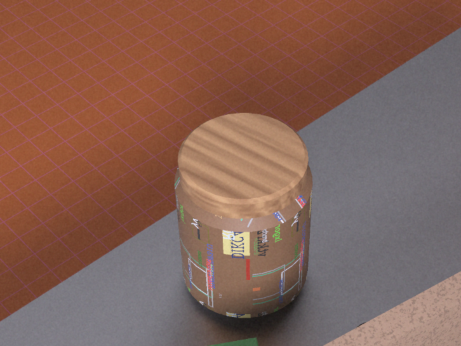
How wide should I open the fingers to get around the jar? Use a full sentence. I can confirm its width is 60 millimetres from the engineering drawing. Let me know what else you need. The true width of the jar is 60 millimetres.
